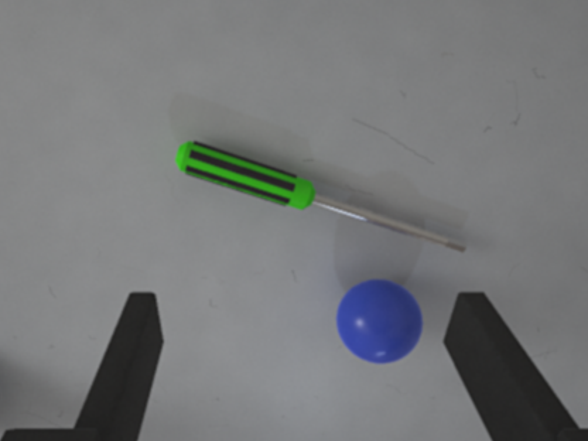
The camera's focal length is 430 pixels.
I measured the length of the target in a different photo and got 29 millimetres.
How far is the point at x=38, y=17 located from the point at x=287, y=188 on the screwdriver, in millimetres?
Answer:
approximately 110 millimetres
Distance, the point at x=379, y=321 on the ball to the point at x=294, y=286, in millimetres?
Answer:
approximately 50 millimetres
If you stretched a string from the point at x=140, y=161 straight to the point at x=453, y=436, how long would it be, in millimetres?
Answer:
approximately 263 millimetres
